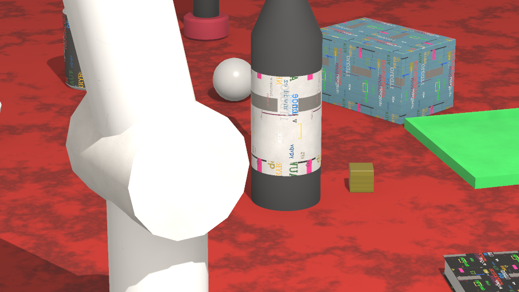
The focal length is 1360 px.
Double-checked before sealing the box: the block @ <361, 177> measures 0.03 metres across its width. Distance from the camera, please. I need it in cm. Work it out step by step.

True span: about 3.0 cm (as stated)
Endpoints: (349, 177), (373, 177)
Apparent span = 373 - 349 = 24 px
Distance from the camera = focal length * true span / apparent span = 1360 * 3.0 / 24 = 170.0 cm
